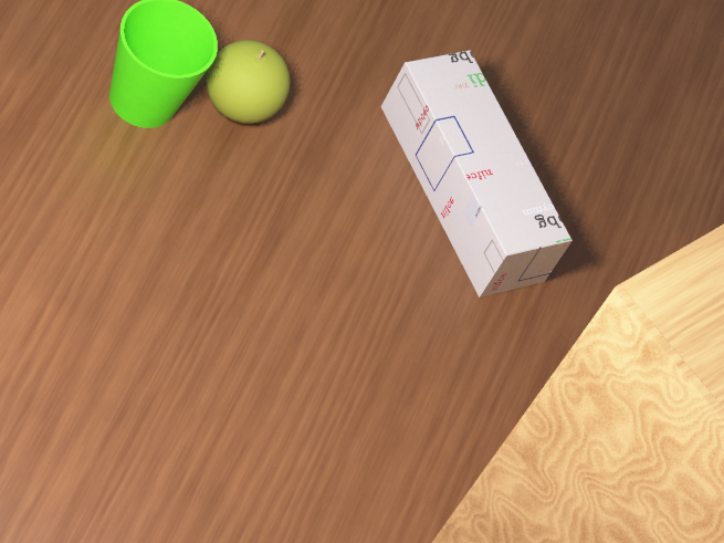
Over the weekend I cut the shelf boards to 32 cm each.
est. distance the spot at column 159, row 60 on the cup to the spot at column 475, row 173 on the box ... 29 cm.
